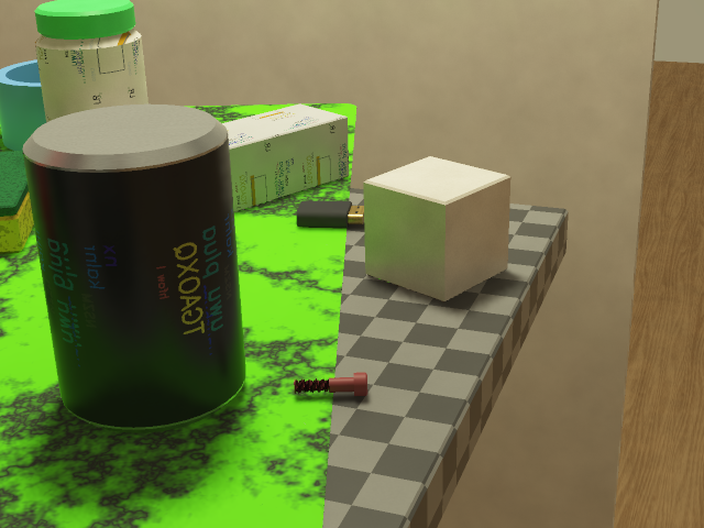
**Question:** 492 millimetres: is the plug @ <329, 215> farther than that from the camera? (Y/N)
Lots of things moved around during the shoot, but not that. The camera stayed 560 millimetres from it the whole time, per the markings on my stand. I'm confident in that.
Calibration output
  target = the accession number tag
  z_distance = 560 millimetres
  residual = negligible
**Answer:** Y.

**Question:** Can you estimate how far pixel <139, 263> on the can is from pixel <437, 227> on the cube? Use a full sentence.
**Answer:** The distance from pixel <437, 227> on the cube to pixel <139, 263> on the can is 156 millimetres.

